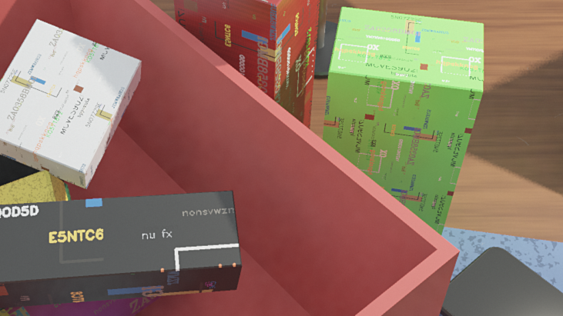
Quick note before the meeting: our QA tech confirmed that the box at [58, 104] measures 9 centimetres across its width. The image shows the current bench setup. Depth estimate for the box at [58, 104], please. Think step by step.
Actual size = 9.0 cm (as stated)
Endpoints: (4, 75), (115, 130)
Size in pixels = √((115 − 4)² + (130 − 75)²) = 124 px
Focal length ≈ 810 px
Distance = focal length × actual size / size in pixels = 810 × 9.0 / 124 = 58.8 cm
